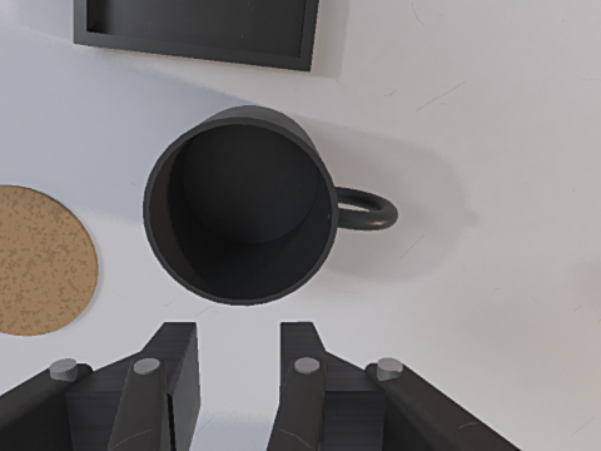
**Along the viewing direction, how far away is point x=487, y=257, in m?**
0.335m.

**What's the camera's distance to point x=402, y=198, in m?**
0.321m.

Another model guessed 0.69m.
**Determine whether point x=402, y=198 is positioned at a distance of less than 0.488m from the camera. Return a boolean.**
True

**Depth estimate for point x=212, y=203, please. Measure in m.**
0.312m.

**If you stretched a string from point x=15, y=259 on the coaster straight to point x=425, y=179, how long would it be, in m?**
0.266m.

